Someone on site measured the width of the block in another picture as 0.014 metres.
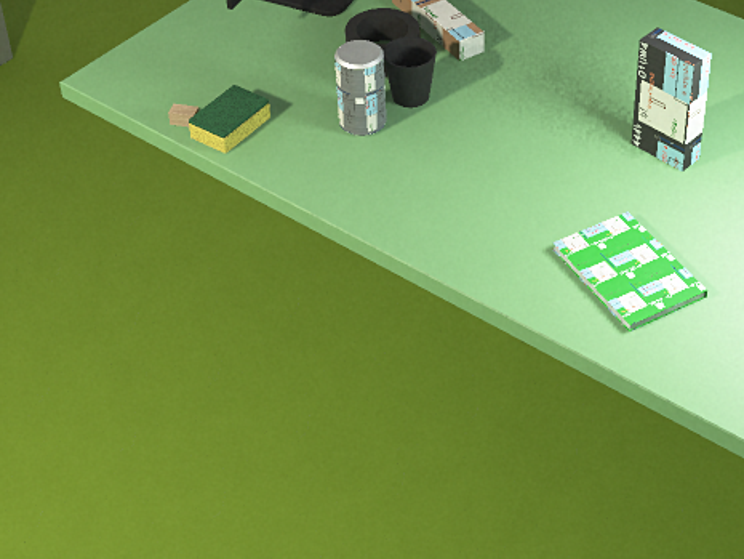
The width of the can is 0.06 metres.
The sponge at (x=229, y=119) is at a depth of 2.21 metres.
